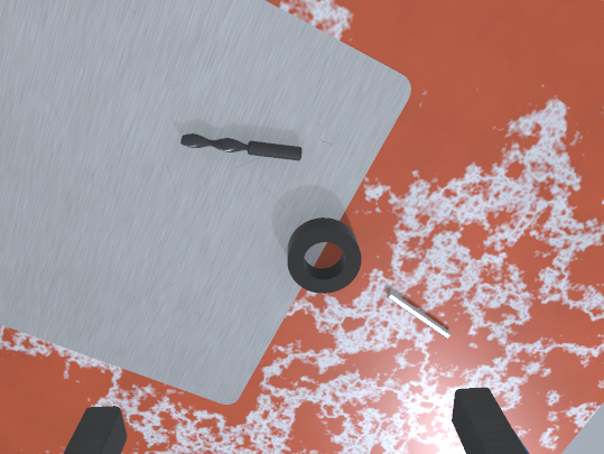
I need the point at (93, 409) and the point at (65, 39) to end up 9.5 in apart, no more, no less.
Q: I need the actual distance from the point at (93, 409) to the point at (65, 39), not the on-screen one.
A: Approximately 10.8 in.
